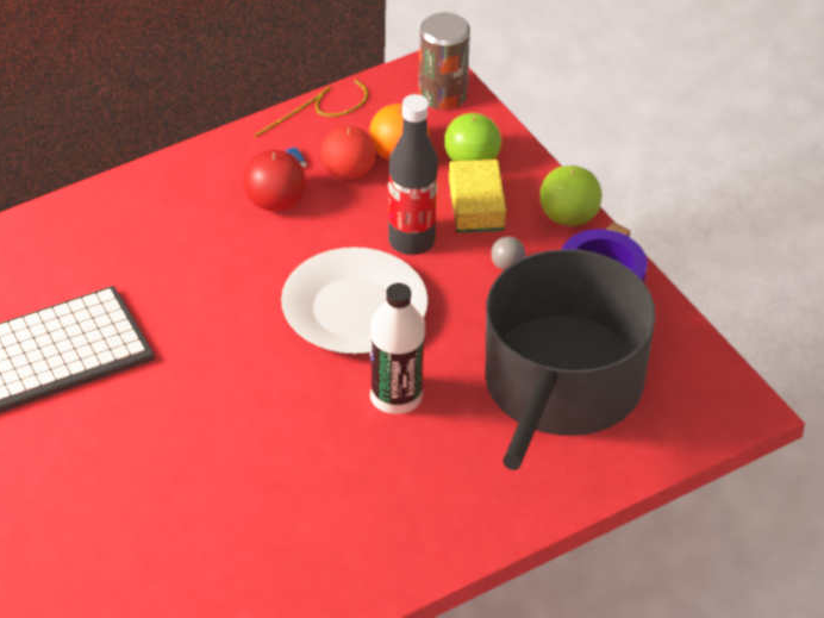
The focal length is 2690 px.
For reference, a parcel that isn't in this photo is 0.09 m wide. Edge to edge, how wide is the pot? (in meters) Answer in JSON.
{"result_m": 0.19}

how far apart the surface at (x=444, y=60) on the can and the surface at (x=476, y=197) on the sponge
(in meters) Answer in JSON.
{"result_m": 0.21}

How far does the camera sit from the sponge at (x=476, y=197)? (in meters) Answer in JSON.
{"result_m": 3.41}

